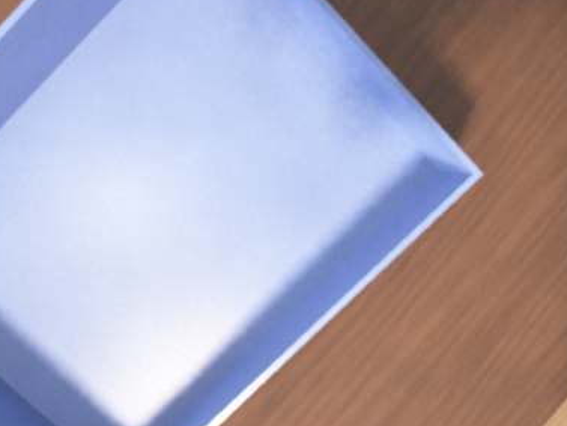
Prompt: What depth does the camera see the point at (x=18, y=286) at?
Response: About 0.295 meters.

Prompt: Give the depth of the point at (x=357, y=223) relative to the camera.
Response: About 0.287 meters.

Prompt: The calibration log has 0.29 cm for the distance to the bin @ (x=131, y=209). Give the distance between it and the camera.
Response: I think there's been a mix-up: it looks like 0.29 meters, not 0.29 cm.

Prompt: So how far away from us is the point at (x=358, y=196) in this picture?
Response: About 0.285 meters.

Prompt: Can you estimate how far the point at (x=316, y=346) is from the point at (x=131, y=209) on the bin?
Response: About 0.12 meters.

